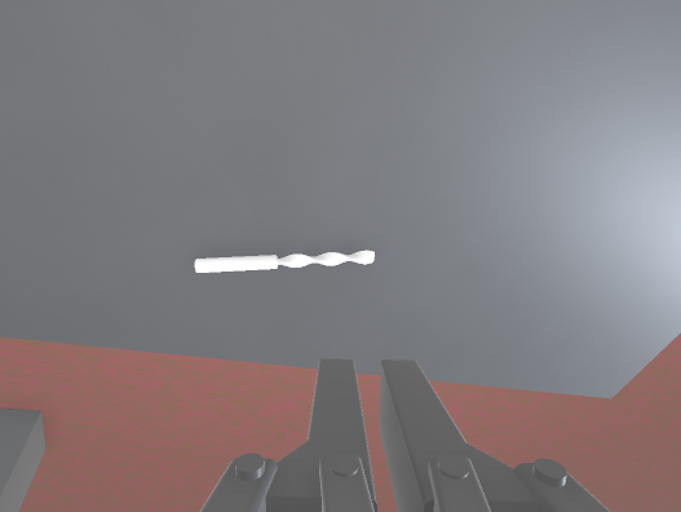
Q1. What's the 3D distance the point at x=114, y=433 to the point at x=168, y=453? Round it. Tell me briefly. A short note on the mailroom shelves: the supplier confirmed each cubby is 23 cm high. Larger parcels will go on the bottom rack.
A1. From the point at x=114, y=433 to the point at x=168, y=453 it is 21 cm.

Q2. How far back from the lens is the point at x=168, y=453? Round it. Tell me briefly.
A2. The distance from the camera to the point at x=168, y=453 is 146 cm.

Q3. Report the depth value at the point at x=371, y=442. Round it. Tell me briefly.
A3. Relative to the camera, the point at x=371, y=442 sits at a depth of 163 cm.

